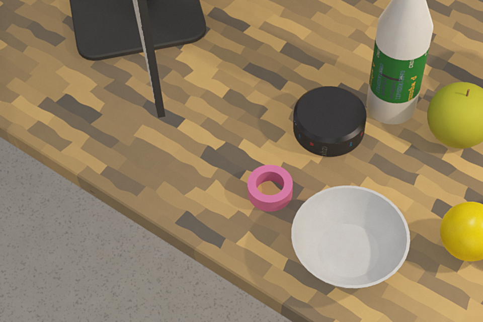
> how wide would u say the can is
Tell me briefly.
Something like 83 millimeters.
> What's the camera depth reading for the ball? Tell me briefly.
Roughly 886 millimeters.
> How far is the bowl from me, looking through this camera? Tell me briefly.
Roughly 946 millimeters from the viewpoint.
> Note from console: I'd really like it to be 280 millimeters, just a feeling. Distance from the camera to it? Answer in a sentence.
It's roughly 946 millimeters from the lens.
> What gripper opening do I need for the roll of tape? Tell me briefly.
Maybe 49 millimeters.
